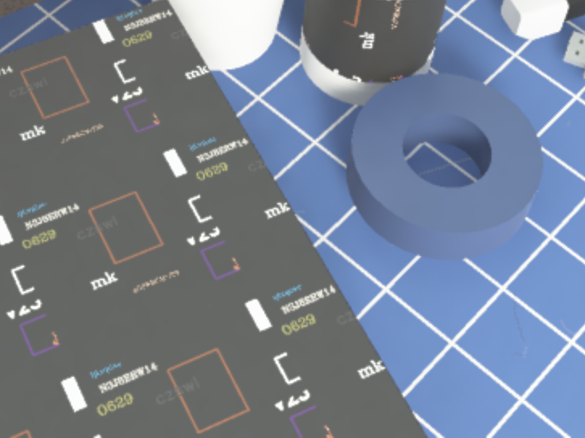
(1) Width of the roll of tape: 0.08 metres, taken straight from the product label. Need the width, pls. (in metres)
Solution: 0.08 meters
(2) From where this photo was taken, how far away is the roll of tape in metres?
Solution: about 0.573 meters
